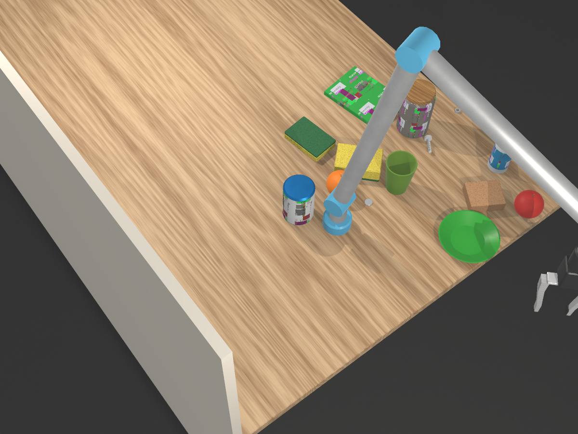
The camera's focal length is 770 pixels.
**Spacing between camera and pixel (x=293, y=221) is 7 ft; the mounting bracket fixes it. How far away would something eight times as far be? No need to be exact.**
56 ft.

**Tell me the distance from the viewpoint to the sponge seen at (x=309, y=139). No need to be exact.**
7 ft.

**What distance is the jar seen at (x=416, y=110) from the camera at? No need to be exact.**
7 ft.

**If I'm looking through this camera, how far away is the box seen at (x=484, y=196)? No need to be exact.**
7 ft.

